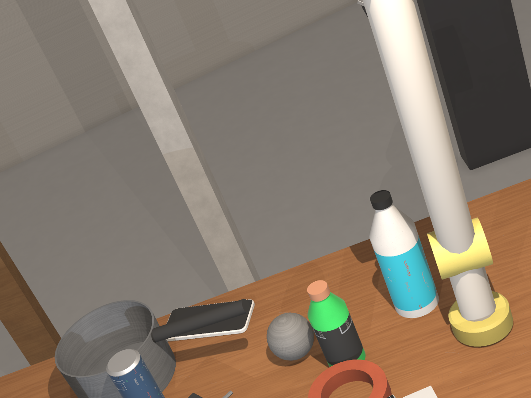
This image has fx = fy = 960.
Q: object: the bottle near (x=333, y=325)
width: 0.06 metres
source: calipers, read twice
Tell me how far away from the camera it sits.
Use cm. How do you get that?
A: Real size = 6.0 cm (from the question)
Edge pixels: (313, 330), (350, 316)
Size in pixels = √((350 − 313)² + (330 − 316)²) = 40 px
Depth = focal length × real size ÷ size in pixels = 960 × 6.0 ÷ 40 = 144.0 cm
